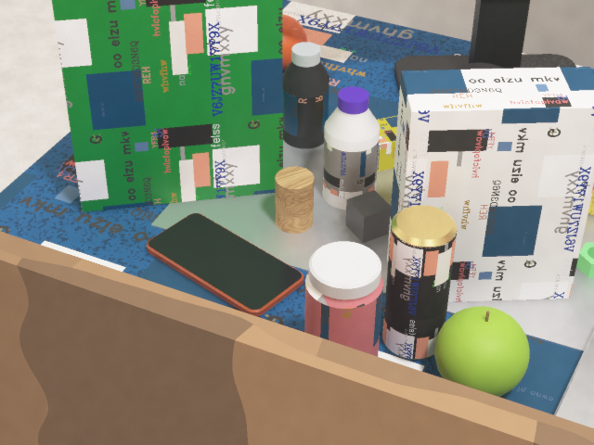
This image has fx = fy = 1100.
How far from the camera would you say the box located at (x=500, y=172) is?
920 millimeters from the camera.
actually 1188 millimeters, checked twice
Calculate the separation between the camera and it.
It's 1188 millimeters away.
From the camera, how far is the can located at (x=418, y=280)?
1152 millimeters.
